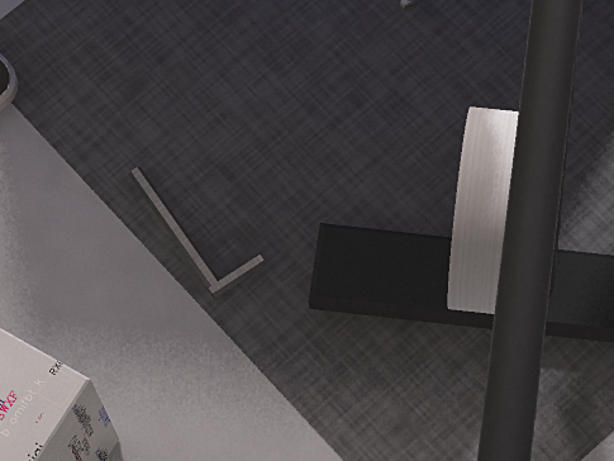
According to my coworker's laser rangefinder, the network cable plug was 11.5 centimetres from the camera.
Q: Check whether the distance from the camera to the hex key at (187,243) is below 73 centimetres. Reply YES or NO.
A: NO
